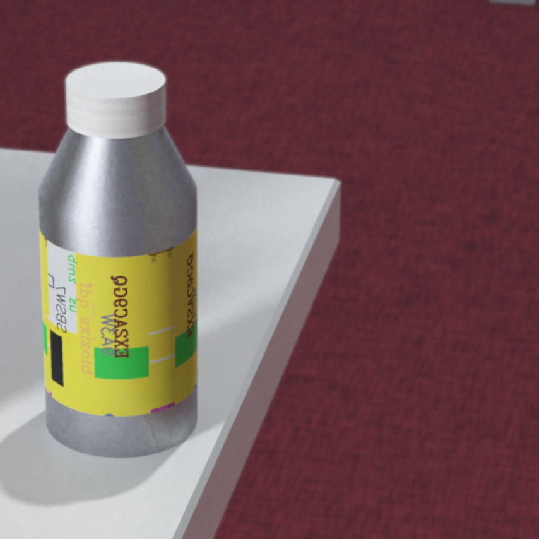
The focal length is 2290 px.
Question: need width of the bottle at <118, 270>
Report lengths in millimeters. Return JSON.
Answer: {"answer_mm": 48}

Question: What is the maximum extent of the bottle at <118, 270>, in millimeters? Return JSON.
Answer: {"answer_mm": 123}

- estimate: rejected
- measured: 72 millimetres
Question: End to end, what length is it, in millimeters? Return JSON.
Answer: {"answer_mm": 72}

